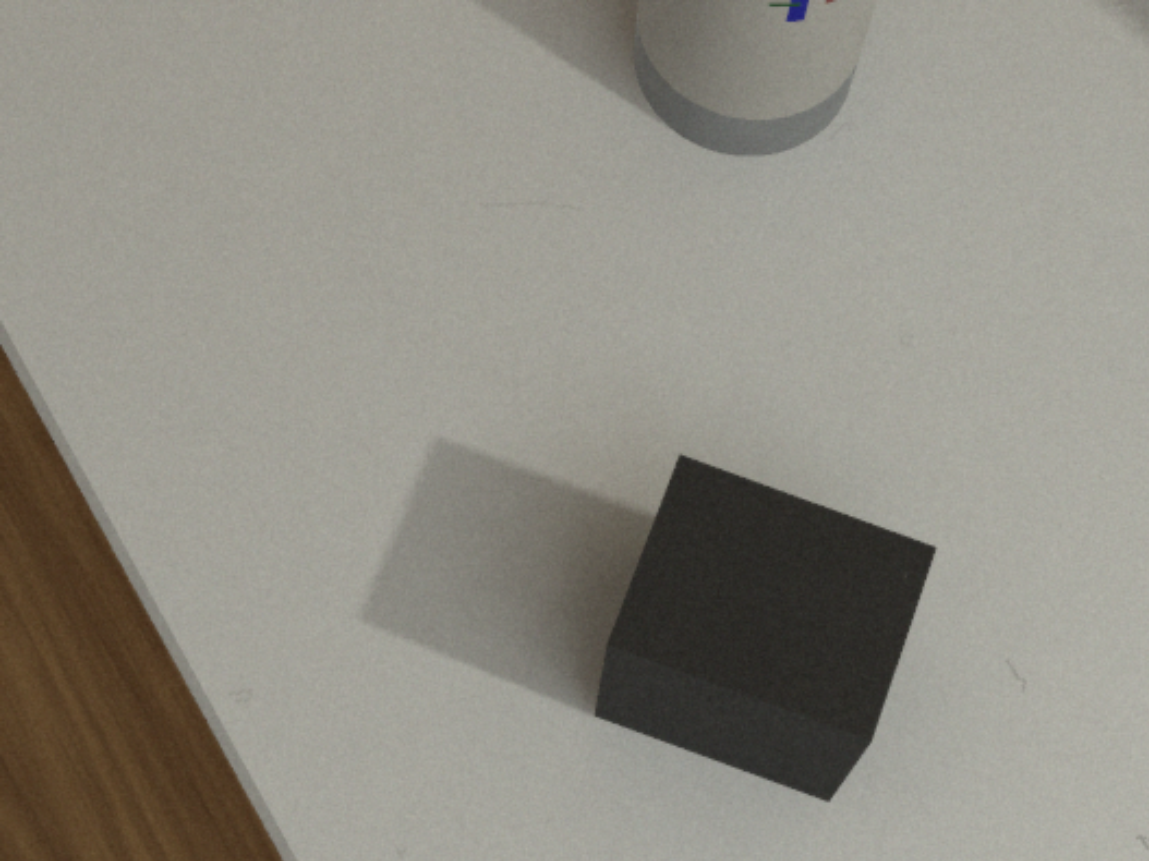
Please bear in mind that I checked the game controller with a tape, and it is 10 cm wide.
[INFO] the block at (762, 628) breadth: 4 cm.
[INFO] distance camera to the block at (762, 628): 36 cm.
